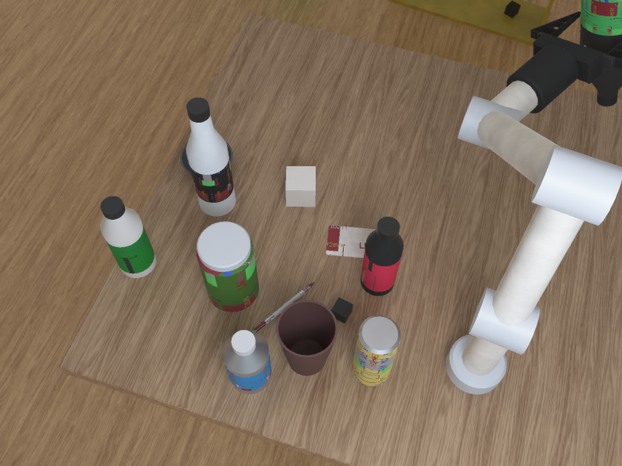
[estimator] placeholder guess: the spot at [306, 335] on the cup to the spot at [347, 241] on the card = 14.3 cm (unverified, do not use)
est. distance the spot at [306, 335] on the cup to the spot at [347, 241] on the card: 17.8 cm
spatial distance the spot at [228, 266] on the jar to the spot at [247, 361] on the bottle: 12.6 cm
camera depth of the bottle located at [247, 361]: 83.8 cm
